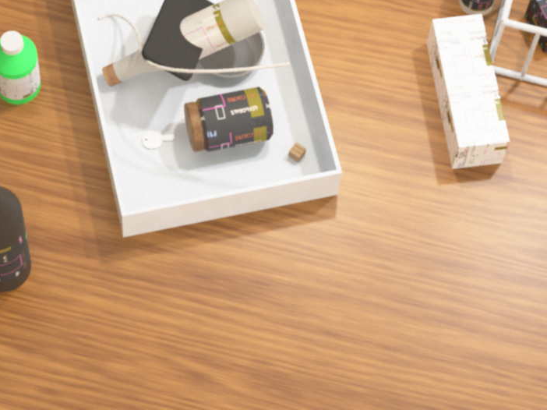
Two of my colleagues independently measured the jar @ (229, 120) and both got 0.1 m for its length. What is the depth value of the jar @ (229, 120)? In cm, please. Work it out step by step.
Real span = 10.0 cm (from the question)
Edge pixels: (186, 128), (270, 111)
Span in pixels = √((270 - 186)² + (128 - 111)²) = 86 px
Focal length ≈ 1970 px
Depth = focal length × real span / span in pixels = 1970 × 10.0 / 86 = 229.1 cm
